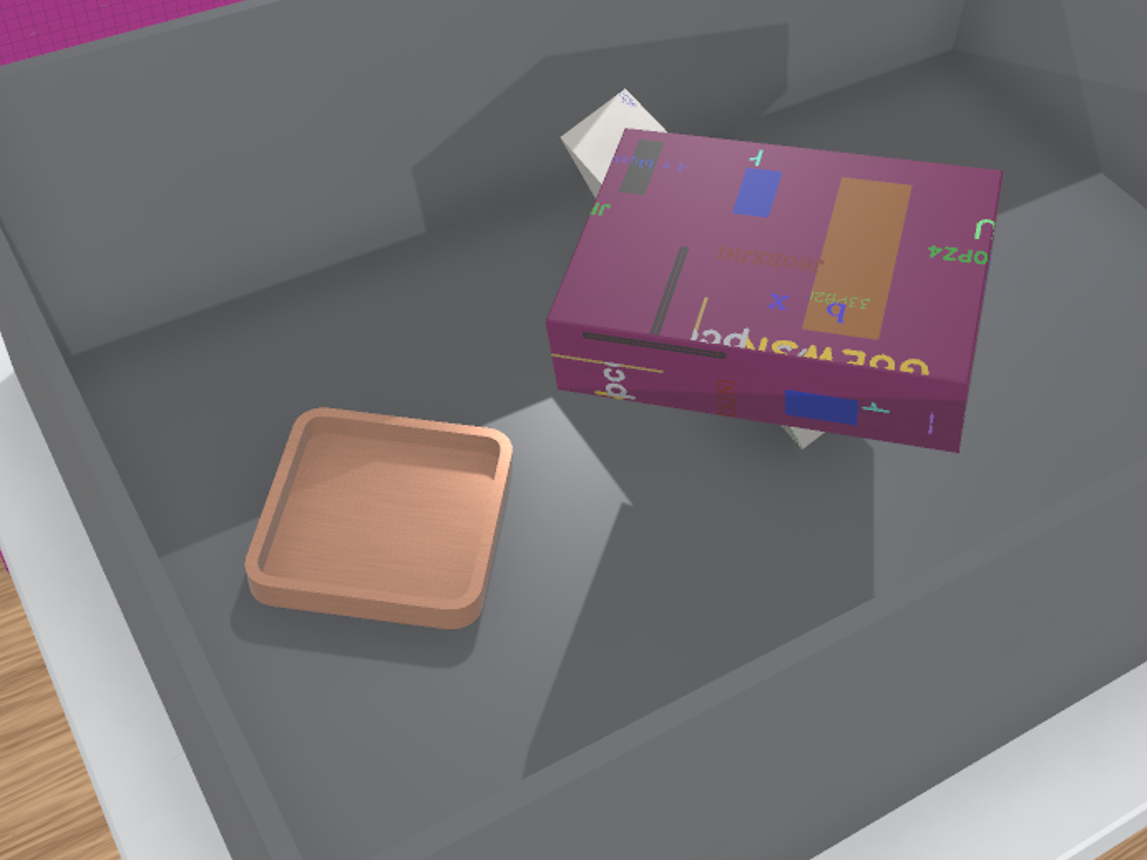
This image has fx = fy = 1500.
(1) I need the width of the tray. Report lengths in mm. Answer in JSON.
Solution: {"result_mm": 105}
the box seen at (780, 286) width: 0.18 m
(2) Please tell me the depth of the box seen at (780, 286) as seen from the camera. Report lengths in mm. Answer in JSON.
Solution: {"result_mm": 652}
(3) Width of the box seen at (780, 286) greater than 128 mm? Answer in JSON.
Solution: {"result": true}
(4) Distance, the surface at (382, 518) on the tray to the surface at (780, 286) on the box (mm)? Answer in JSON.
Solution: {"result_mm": 236}
